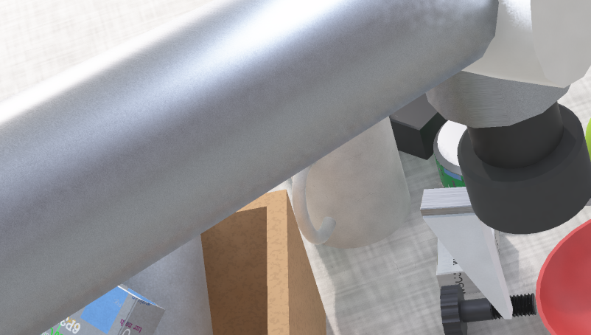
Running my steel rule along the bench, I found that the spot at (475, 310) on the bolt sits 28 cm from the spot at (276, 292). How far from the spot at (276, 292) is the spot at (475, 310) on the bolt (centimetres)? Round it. Straight line: 28 cm.
